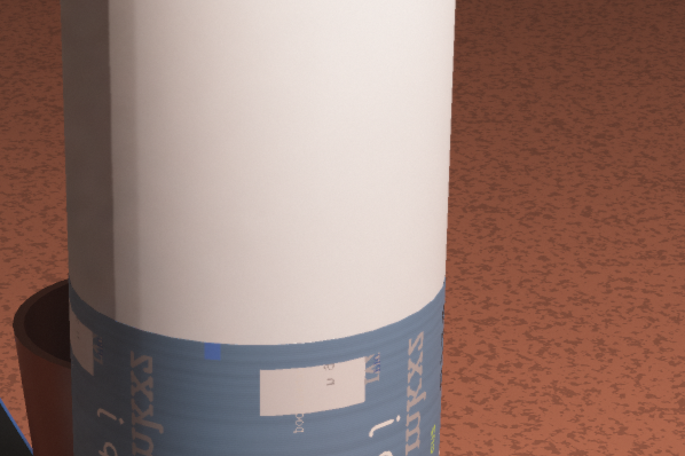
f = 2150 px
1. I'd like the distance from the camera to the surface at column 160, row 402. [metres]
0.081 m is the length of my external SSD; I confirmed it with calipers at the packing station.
0.472 m, roughly.
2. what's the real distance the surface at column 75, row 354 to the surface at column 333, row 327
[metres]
0.068 m
